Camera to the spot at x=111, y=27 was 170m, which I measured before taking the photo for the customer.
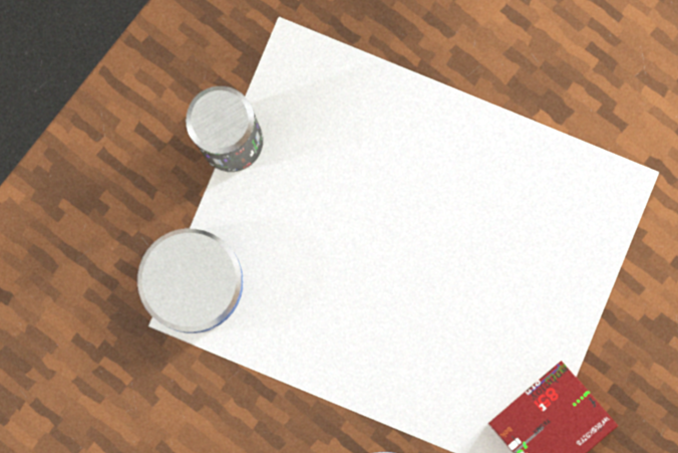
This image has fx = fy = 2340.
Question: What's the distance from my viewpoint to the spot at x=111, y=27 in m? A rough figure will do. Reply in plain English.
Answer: That 170m doesn't fit this picture. I'd estimate 2.8m.

